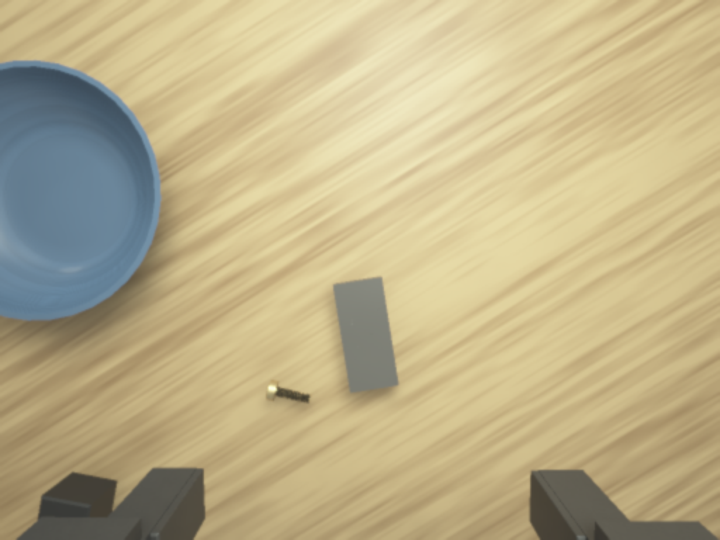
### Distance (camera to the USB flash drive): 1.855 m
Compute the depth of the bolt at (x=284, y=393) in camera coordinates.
About 0.242 m.

